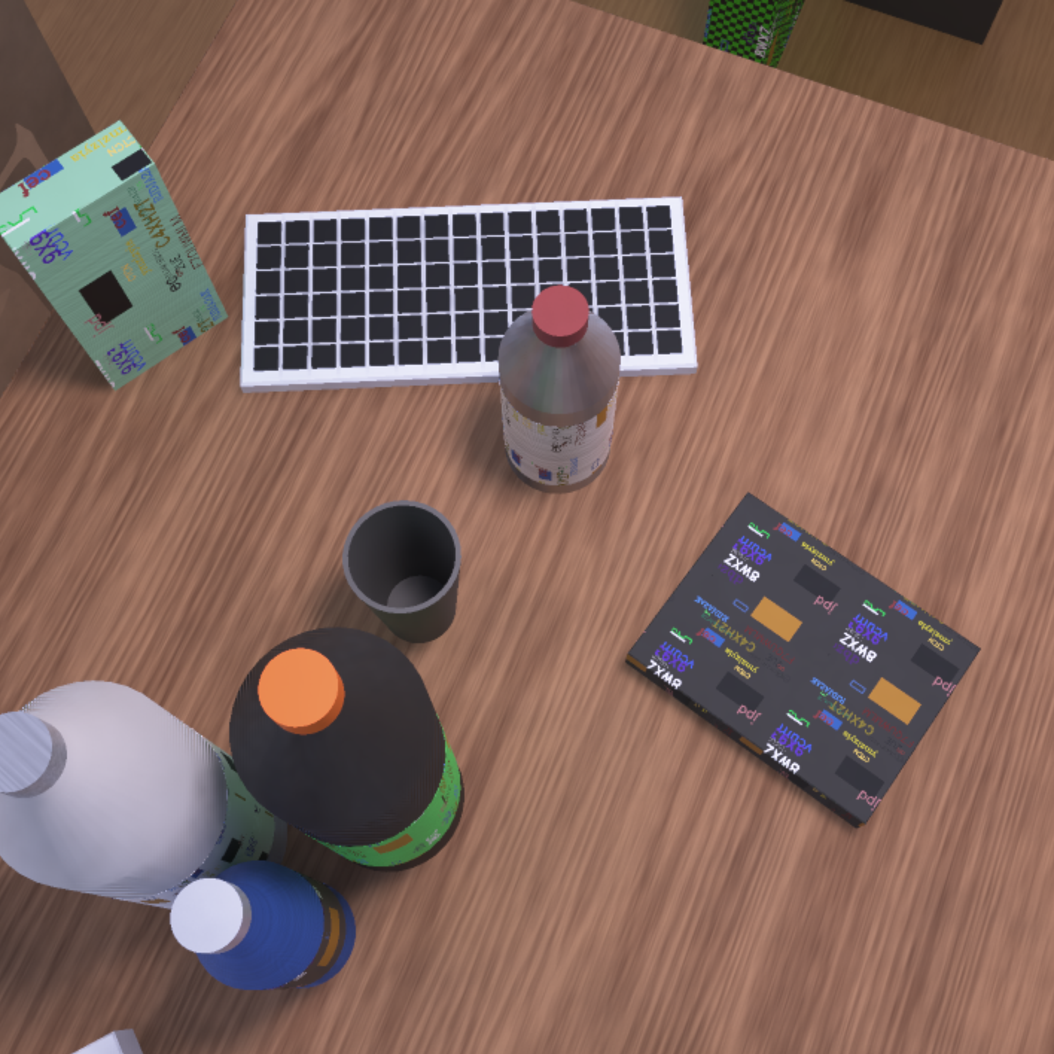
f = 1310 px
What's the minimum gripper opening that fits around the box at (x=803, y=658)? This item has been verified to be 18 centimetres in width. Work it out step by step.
Actual span ≈ 18.0 cm (your figure)
No estimate is needed, so the answer is 18.0 cm.
